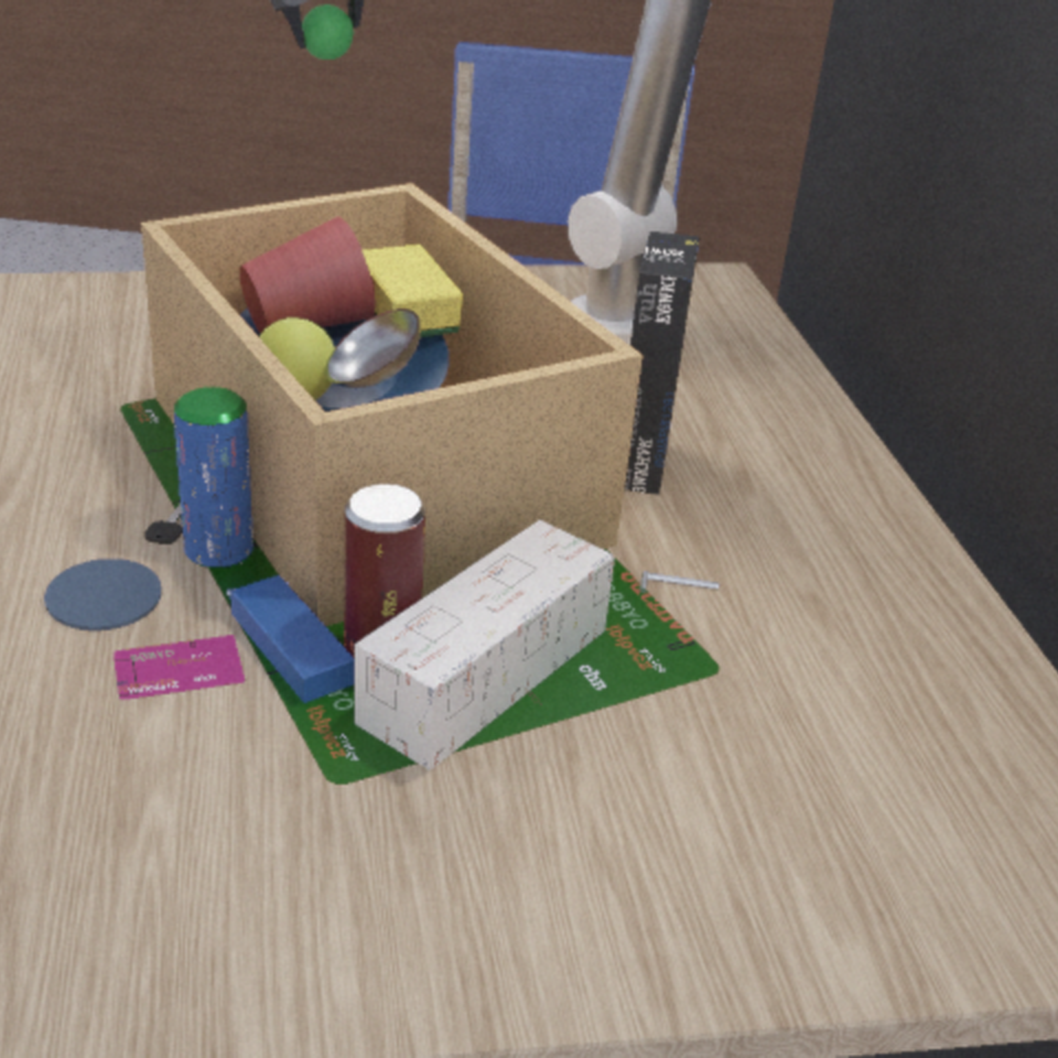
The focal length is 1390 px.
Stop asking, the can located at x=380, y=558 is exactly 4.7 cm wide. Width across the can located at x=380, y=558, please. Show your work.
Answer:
True size = 4.7 cm (as stated)
Answer: 4.7 cm
